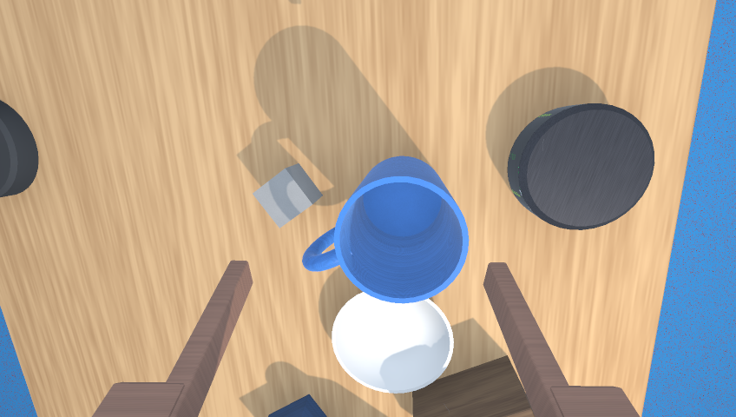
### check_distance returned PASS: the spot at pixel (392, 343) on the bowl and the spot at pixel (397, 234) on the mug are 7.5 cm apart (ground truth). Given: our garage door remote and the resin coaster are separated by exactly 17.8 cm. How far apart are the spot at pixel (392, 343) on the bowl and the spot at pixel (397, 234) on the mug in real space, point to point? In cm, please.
7.5 cm

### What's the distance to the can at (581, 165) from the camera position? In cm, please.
16 cm

